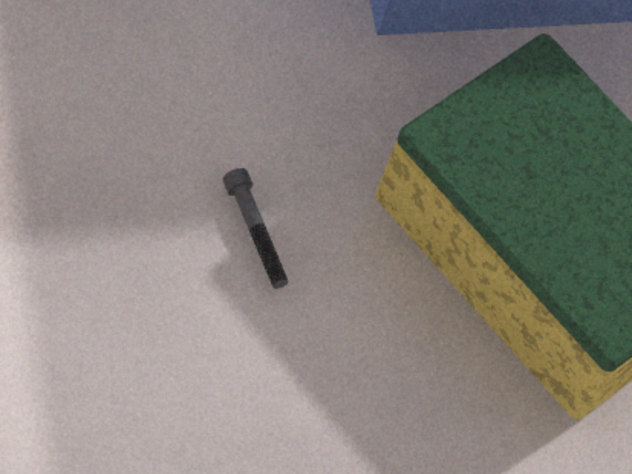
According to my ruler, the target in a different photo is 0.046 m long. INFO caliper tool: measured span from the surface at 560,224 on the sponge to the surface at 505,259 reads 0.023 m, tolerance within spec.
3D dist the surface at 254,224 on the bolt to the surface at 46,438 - 0.108 m
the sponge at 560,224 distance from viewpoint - 0.853 m
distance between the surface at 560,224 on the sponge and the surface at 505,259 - 0.023 m
